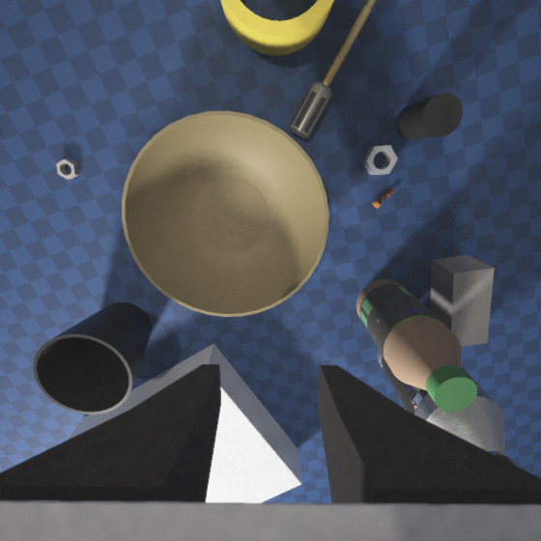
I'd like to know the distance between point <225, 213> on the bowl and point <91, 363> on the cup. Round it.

Roughly 21 cm

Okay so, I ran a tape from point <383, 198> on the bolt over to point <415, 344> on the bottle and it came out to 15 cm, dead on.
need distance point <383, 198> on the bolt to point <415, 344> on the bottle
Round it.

15 cm

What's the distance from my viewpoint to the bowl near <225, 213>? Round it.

Roughly 33 cm

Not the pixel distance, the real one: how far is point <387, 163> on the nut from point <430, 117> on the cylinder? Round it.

Roughly 6 cm

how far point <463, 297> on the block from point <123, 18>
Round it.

Roughly 41 cm

